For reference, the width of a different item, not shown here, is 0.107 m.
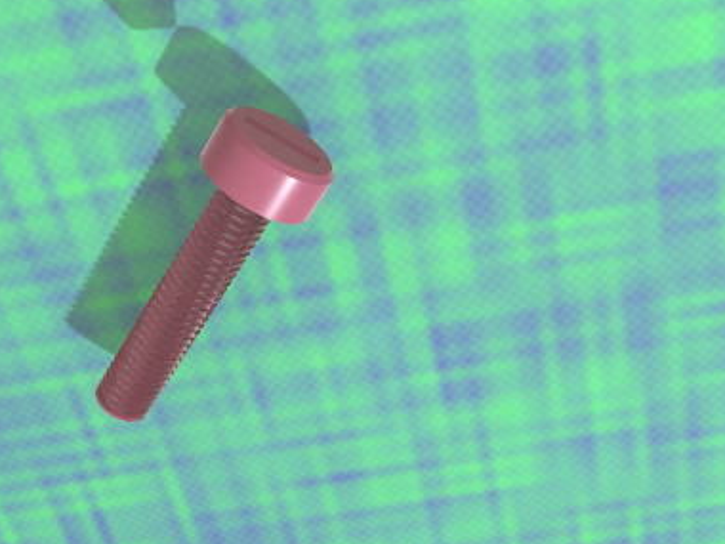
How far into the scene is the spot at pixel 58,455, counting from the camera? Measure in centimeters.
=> 21.5 cm
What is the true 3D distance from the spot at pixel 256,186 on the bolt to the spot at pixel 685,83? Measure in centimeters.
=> 8.2 cm
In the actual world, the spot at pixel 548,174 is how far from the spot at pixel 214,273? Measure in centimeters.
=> 6.7 cm
